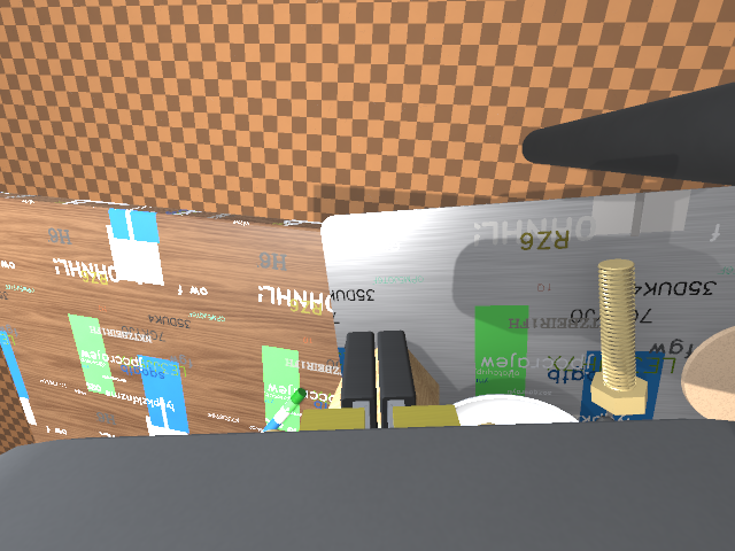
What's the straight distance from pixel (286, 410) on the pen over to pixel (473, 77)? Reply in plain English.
Close to 977 mm.

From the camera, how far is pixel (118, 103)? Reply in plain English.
Close to 1170 mm.

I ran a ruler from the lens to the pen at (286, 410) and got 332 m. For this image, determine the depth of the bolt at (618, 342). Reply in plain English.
Close to 234 mm.

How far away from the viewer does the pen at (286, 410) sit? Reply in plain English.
Roughly 332 mm. The 332 m figure must have the wrong number or unit.

